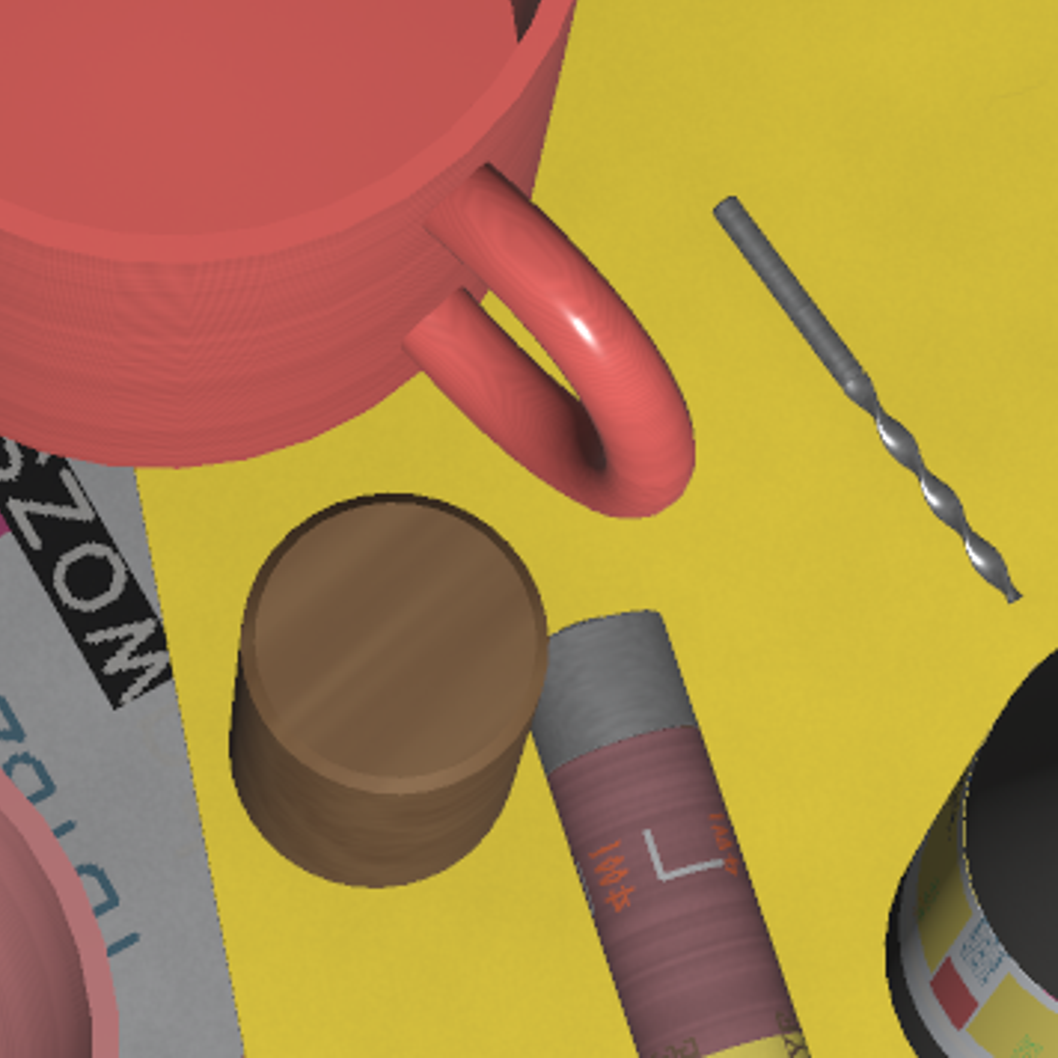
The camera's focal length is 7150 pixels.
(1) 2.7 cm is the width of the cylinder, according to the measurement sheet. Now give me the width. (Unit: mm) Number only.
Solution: 27
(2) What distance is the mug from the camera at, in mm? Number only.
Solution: 706
